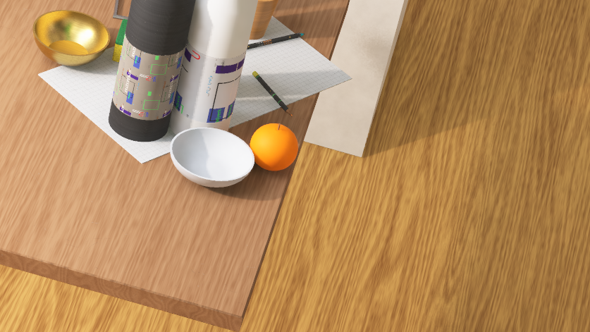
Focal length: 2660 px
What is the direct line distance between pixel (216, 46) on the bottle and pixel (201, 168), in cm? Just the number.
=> 18
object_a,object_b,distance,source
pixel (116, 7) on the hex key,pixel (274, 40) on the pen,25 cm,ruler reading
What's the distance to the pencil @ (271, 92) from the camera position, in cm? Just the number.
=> 401
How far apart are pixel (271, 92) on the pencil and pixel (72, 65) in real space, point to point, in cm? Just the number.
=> 30
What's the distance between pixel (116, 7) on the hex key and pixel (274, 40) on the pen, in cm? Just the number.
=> 25
